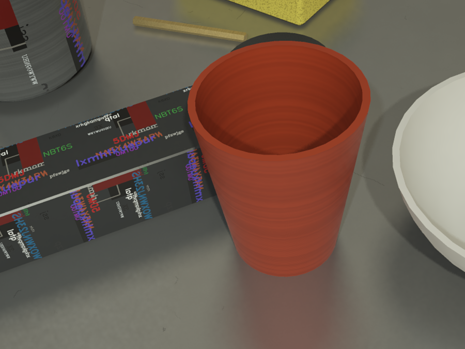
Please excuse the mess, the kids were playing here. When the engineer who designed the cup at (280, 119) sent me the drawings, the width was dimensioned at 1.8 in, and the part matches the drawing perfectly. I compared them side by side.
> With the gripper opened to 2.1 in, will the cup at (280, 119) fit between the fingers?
yes
